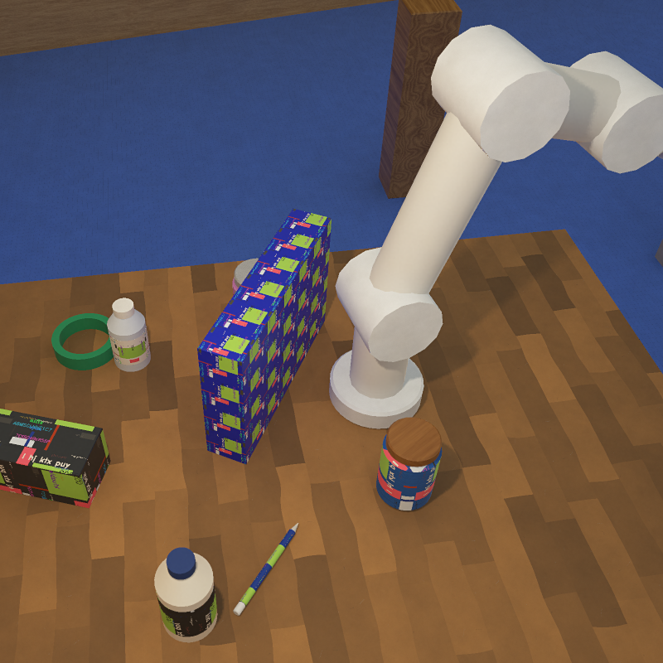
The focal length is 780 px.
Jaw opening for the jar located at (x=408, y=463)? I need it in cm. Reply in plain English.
The jar located at (x=408, y=463) has a width of 6.8 centimetres.
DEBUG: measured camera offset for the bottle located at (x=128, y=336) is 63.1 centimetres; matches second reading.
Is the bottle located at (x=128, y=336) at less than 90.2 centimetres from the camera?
Yes
